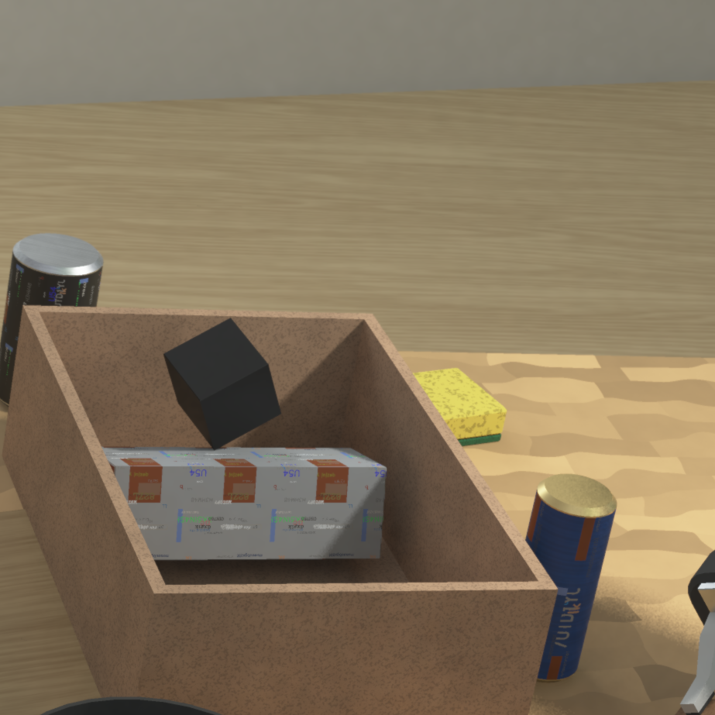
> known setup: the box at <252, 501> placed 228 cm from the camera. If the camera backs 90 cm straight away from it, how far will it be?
318 cm
